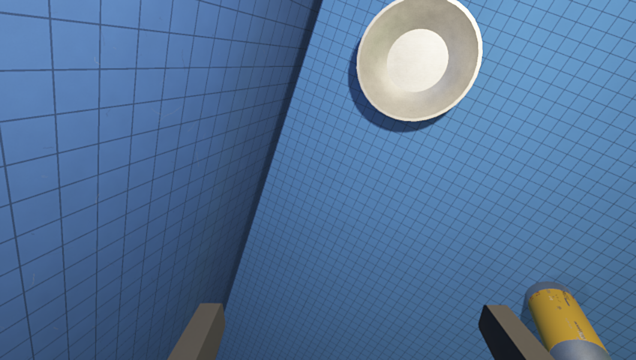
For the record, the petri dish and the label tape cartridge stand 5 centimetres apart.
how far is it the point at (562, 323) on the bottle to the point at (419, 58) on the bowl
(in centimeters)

34 centimetres.

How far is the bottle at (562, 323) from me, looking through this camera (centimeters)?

34 centimetres.

